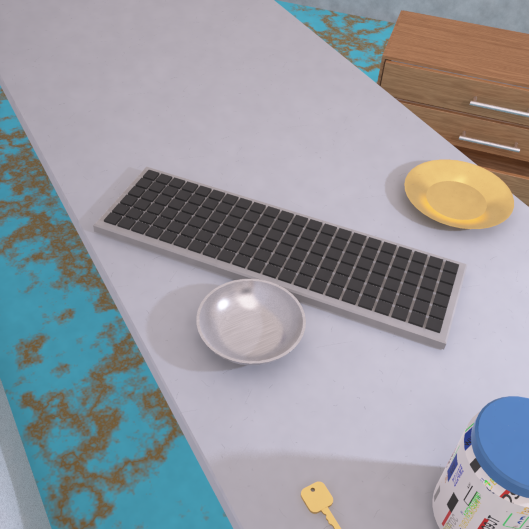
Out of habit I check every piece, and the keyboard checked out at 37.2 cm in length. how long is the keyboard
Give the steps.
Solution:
True size ≈ 37.2 cm (given)
No estimate is needed, so the answer is 37.2 cm.
